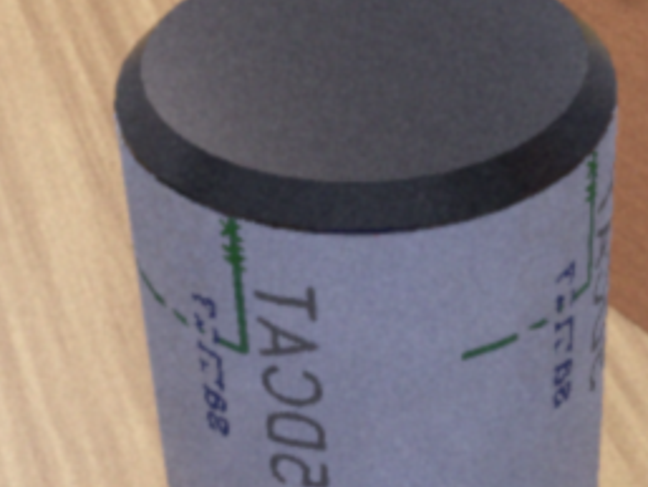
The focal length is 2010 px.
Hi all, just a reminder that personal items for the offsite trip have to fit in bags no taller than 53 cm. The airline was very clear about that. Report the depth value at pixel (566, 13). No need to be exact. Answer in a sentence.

The camera sees pixel (566, 13) at a depth of 27 cm.

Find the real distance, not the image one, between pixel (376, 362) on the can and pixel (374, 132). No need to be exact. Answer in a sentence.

Going straight from pixel (376, 362) on the can to pixel (374, 132) covers 3 cm.

